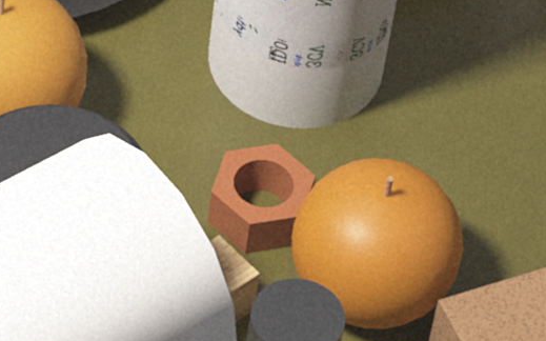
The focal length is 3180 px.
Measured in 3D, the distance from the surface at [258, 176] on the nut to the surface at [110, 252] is 50cm.
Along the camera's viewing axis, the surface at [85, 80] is 131cm out.
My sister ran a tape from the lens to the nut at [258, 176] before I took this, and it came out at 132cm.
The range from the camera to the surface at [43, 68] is 128cm.
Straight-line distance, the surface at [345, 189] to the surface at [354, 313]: 5cm.
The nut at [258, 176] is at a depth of 132cm.
